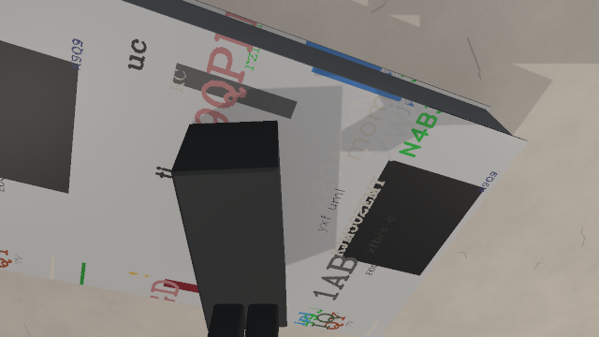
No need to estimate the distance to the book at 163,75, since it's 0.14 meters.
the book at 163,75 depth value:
0.14 meters
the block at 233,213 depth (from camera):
0.131 meters
